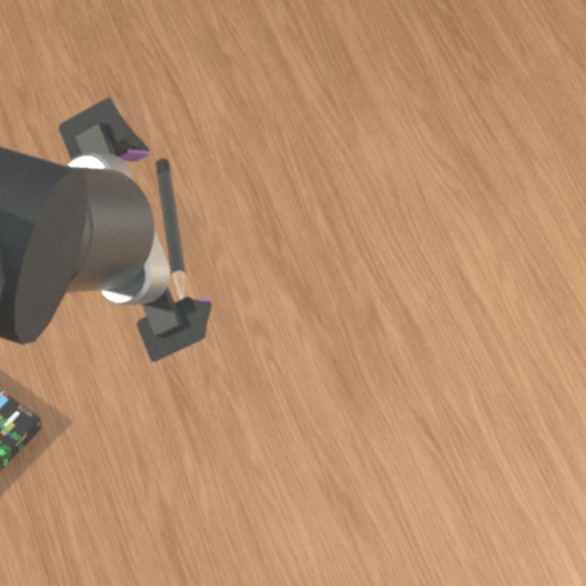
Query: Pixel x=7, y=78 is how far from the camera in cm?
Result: About 155.4 cm
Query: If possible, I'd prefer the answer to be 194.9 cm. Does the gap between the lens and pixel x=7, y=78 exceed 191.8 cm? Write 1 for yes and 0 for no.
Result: 0
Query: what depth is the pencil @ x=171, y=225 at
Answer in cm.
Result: About 107.1 cm
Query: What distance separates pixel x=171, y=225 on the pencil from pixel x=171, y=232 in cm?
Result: About 0.6 cm
